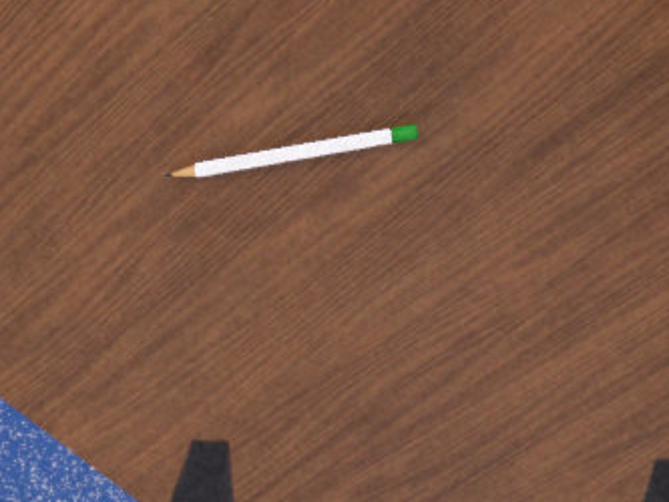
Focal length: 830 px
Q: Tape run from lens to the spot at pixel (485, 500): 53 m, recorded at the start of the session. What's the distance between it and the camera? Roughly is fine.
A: 53 m can't be right. It looks like about 53 centimetres.
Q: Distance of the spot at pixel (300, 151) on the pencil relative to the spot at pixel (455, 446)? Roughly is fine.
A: 21 centimetres
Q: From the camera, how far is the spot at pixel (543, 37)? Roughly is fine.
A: 38 centimetres
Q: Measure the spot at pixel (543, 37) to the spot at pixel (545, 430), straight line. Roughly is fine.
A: 24 centimetres
